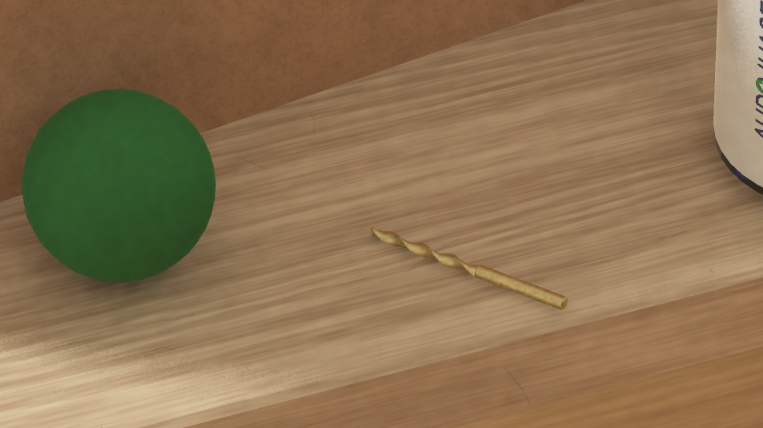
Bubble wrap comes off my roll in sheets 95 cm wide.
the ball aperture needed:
5 cm.
